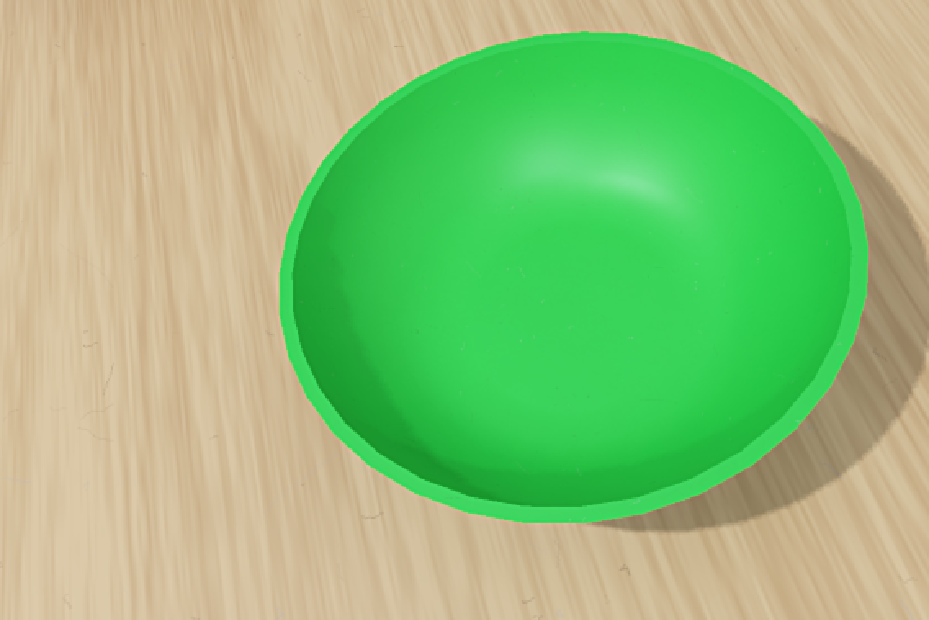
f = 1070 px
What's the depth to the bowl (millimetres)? Looks like 248 millimetres.
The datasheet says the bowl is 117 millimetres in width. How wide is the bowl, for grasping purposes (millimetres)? You said it's 117 millimetres.
